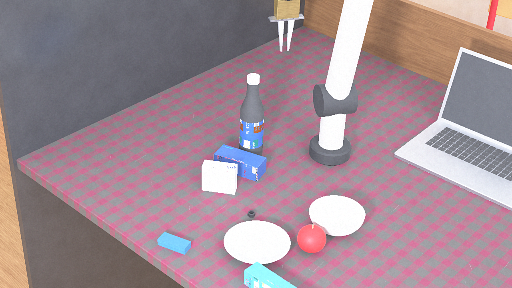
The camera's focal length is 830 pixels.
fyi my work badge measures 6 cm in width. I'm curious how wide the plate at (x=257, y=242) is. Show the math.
Distance from the camera ~ 181.6 cm
Edge pixels: (223, 240), (290, 243)
Span in the image = sqrt((290 - 223)**2 + (243 - 240)**2) = 67 px
Physical span = distance from the camera * span in the image / focal length = 181.6 * 67 / 830 = 14.7 cm
